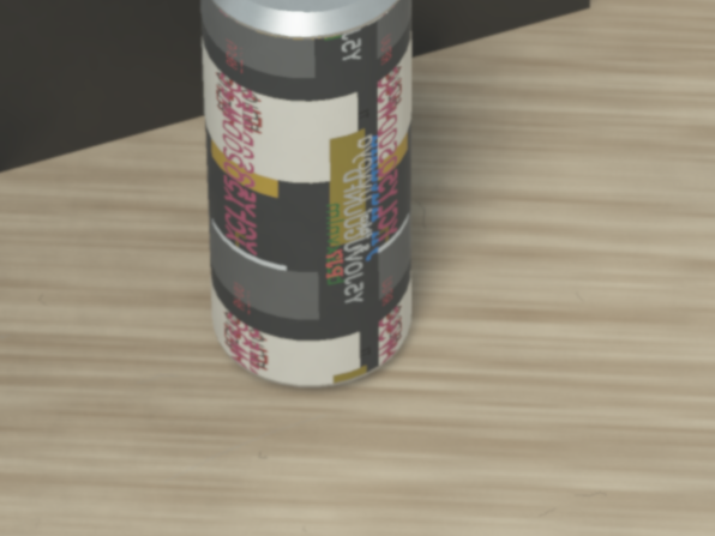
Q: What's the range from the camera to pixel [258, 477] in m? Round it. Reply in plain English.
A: About 1.5 m.
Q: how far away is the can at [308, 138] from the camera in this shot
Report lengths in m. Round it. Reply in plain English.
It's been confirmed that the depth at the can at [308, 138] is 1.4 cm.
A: Roughly 1.4 m. The 1.4 cm figure must have the wrong number or unit.
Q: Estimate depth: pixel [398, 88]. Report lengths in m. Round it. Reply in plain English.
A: I'd say 1.4 m.
